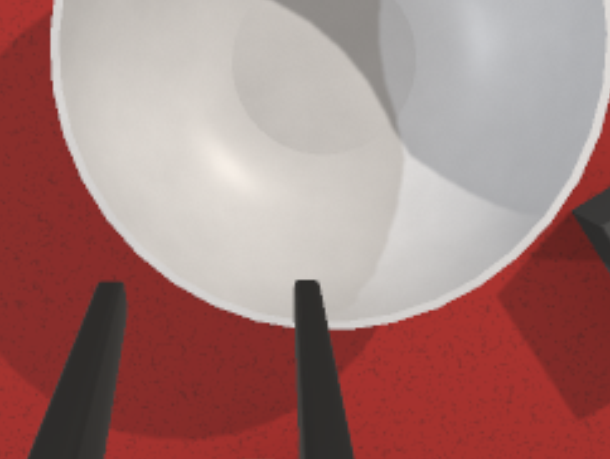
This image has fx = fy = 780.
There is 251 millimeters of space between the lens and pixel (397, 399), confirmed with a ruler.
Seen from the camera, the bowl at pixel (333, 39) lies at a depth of 226 millimeters.
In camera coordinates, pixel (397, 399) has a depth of 251 millimeters.
